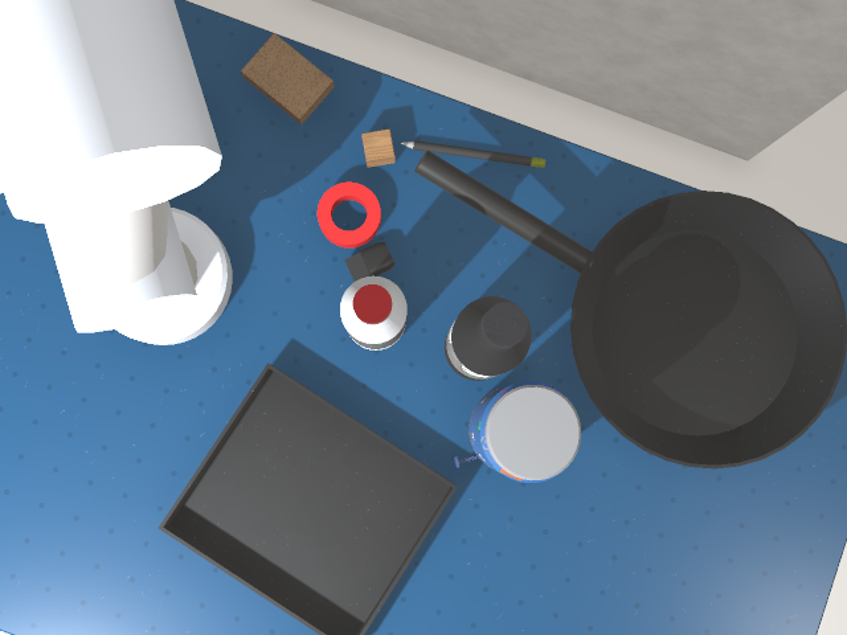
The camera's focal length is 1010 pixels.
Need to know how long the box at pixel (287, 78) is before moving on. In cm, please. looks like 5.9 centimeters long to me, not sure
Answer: 7.2 centimeters
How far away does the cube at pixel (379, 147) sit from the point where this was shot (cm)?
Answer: 89.9 centimeters
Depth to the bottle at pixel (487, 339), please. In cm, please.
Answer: 68.5 centimeters
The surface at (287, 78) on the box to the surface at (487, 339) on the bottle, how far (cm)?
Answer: 35.9 centimeters
